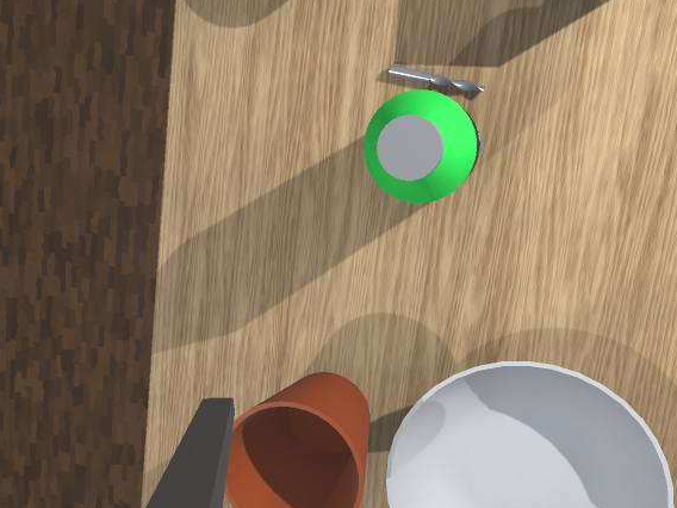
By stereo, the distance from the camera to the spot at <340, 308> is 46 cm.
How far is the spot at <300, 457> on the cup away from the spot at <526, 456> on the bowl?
15.4 cm
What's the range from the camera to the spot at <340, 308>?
46 cm
